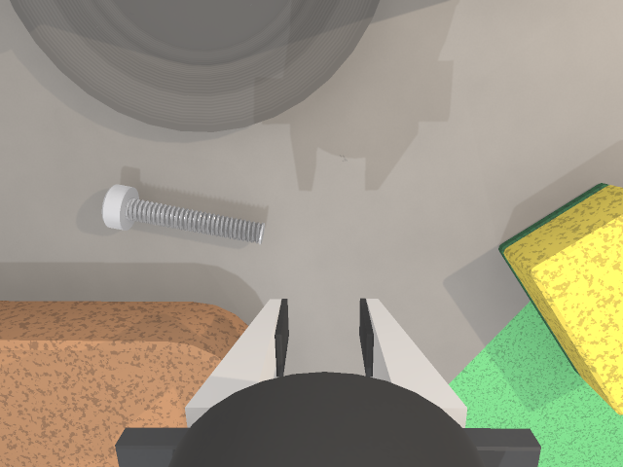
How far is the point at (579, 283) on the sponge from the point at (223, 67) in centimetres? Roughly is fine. 19
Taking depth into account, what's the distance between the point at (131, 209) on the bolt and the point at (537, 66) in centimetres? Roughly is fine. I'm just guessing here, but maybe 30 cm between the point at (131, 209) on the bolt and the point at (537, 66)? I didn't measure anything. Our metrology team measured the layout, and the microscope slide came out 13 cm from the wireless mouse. 21
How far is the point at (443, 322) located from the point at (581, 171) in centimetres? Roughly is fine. 11
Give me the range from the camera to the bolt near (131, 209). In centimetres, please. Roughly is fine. 21
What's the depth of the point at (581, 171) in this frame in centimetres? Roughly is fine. 22
